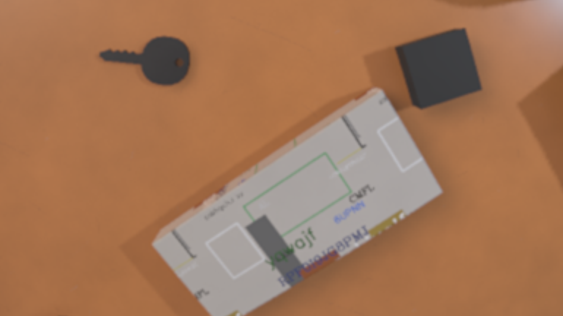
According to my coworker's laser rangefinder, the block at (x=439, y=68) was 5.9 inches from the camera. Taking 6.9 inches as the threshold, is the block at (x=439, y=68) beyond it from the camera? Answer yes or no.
No
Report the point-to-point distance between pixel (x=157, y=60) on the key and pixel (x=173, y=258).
2.7 inches
